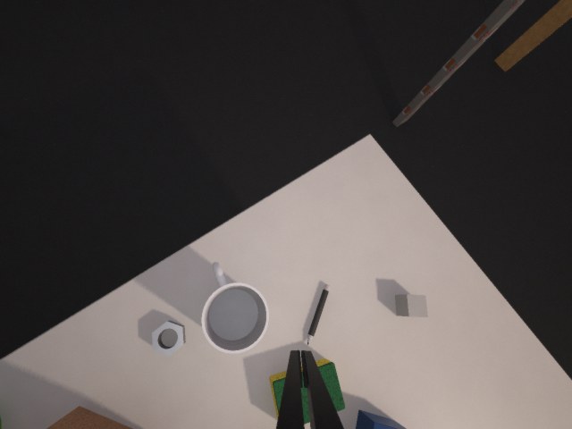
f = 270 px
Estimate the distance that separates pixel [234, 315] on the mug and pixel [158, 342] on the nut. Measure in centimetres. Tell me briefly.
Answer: Straight line: 10.4cm.
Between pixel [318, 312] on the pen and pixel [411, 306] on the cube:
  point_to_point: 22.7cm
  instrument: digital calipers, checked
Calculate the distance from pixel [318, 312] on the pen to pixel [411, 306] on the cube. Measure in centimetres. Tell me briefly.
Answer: I'll go with the given 22.7cm.
